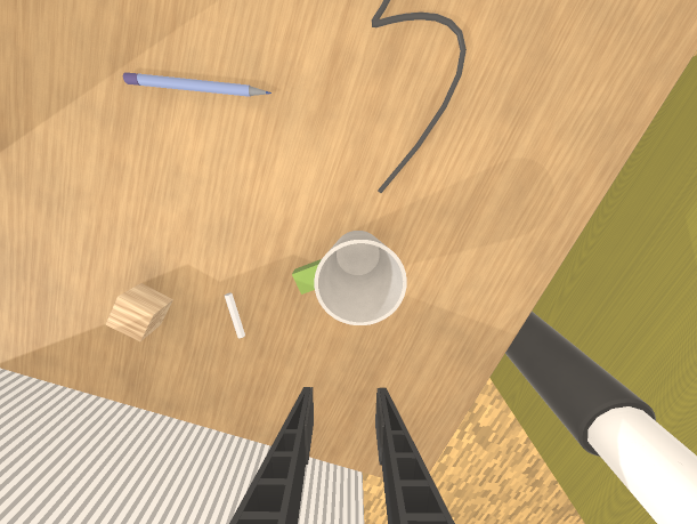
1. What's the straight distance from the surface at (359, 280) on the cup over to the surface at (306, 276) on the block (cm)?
5.4
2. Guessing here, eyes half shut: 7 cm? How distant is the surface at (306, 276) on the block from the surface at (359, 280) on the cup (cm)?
5.4
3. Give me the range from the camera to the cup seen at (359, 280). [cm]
30.9
